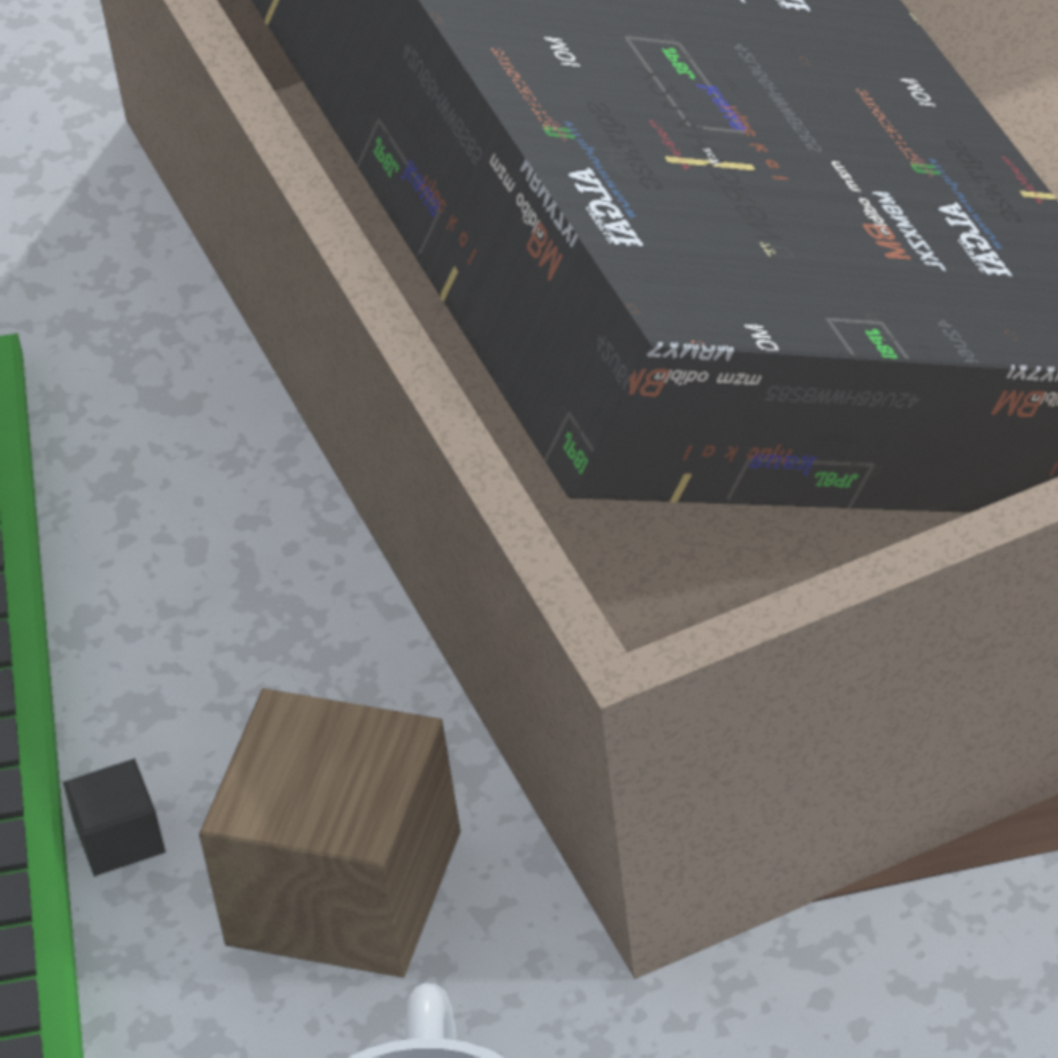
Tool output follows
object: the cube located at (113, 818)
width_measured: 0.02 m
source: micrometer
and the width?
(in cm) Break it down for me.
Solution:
True size = 2.0 cm (given)
There's nothing to calculate: the width is 2.0 cm.
